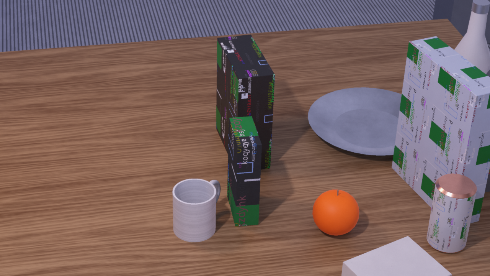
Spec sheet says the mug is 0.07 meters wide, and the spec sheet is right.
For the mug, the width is 0.07 meters.
